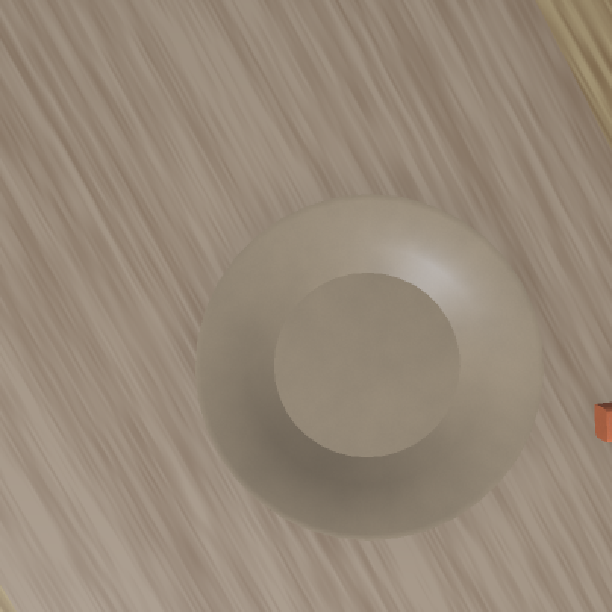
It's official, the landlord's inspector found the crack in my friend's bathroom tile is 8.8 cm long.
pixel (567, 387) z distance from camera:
34.1 cm
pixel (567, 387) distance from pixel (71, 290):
25.8 cm
